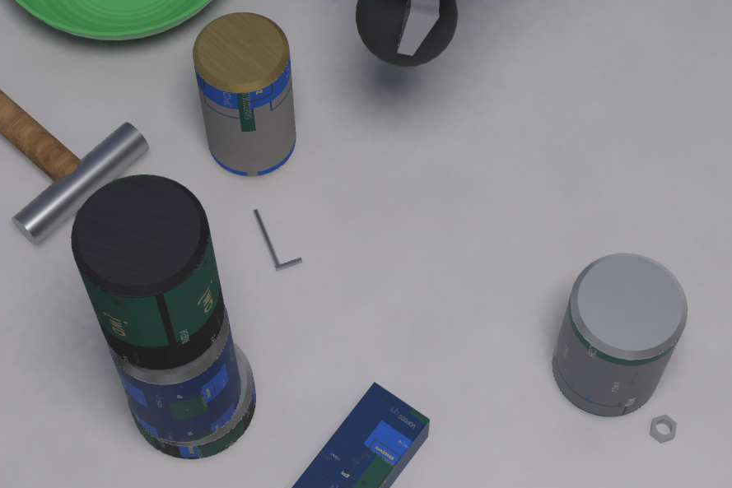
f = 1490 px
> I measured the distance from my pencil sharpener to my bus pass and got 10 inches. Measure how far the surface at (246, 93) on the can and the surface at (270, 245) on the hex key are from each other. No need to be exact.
5 inches
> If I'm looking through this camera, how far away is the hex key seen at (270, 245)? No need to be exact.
42 inches
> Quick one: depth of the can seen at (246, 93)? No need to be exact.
39 inches
